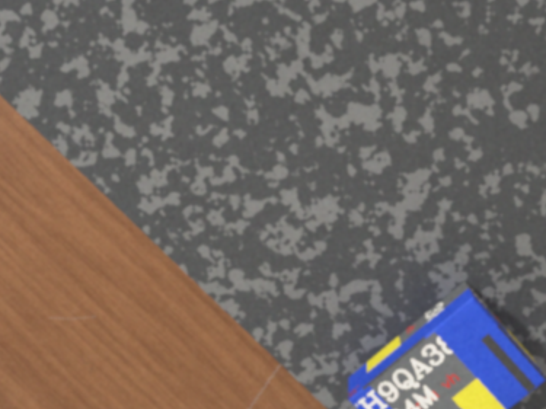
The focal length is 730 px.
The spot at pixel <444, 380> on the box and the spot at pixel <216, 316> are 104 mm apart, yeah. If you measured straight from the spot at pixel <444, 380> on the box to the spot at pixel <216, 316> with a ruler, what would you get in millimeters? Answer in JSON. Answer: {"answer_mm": 104}
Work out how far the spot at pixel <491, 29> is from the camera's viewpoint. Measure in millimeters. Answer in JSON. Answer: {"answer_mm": 292}
